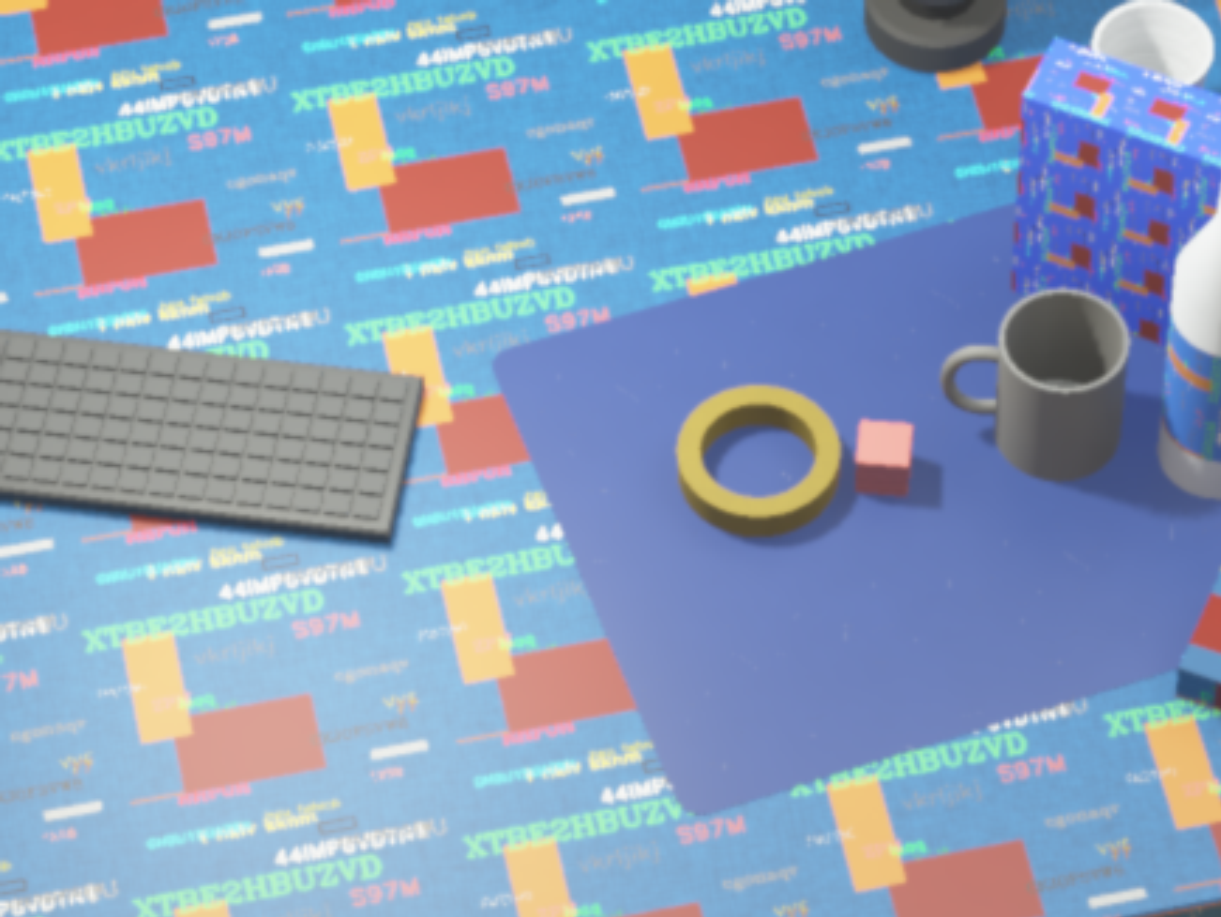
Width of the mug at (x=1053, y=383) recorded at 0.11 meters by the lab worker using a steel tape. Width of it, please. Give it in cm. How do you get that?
Actual size = 11.0 cm (your figure)
Answer: 11.0 cm
